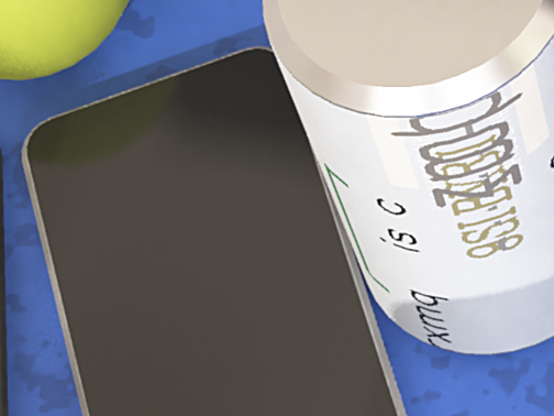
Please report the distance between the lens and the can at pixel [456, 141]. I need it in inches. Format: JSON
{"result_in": 18.6}

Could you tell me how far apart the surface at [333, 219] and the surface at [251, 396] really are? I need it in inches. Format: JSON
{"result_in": 2.1}

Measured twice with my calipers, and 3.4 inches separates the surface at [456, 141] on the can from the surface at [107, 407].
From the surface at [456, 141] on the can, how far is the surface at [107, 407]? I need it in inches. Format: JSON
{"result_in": 3.4}

